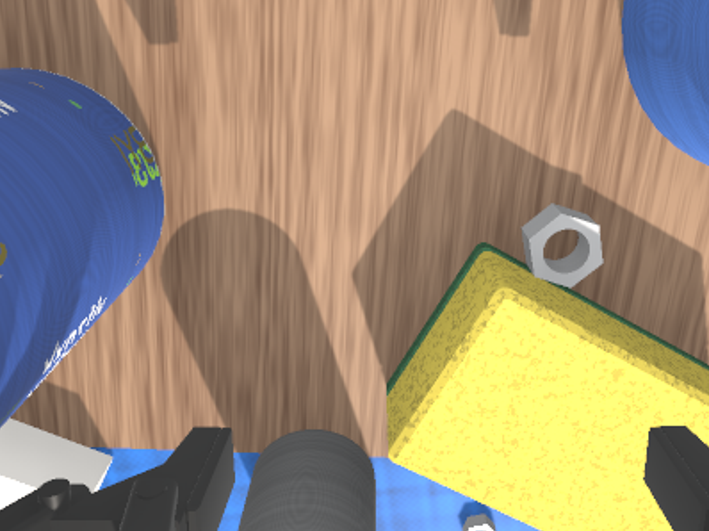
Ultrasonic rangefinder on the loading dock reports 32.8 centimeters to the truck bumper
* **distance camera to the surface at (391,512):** 22.1 centimeters
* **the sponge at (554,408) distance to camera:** 16.3 centimeters
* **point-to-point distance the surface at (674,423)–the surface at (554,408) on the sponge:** 3.2 centimeters
